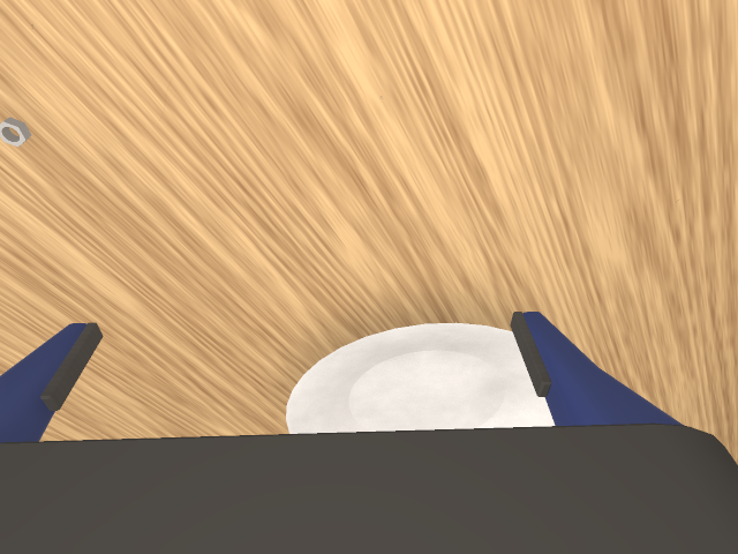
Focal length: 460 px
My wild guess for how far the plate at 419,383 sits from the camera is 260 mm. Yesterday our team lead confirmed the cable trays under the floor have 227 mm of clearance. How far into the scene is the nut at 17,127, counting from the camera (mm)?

189 mm

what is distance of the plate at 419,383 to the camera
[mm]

312 mm

